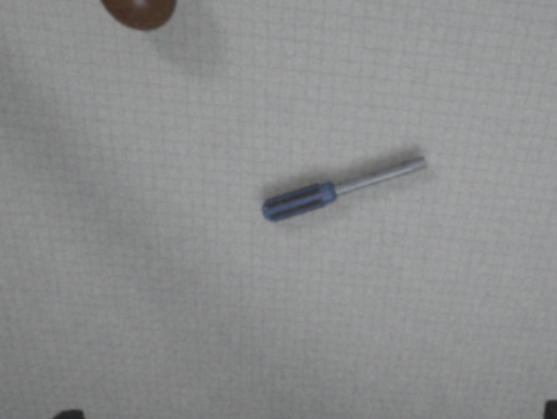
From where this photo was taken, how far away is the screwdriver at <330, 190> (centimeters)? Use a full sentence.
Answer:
The screwdriver at <330, 190> is at a depth of 34.6cm.
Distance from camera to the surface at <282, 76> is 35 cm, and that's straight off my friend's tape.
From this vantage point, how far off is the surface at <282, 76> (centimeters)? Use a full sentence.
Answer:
Measured from the camera, the surface at <282, 76> is 35cm away.
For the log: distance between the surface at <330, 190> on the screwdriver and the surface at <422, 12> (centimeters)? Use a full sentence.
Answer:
The vector from the surface at <330, 190> on the screwdriver to the surface at <422, 12> has a length of 12.5cm.
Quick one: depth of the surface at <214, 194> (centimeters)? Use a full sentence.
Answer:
Along the camera's viewing axis, the surface at <214, 194> is 37.6cm out.
